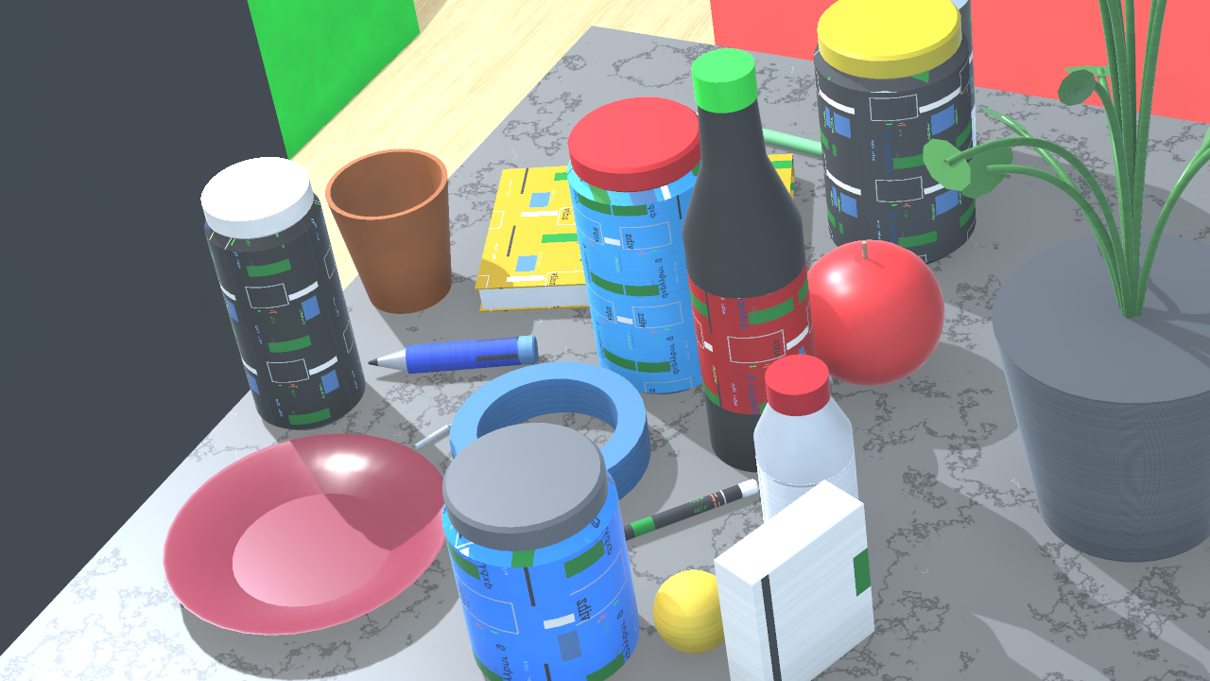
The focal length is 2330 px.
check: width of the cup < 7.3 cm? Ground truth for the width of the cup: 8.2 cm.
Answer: No.
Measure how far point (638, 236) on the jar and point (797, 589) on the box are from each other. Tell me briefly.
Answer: Straight line: 30.7 cm.
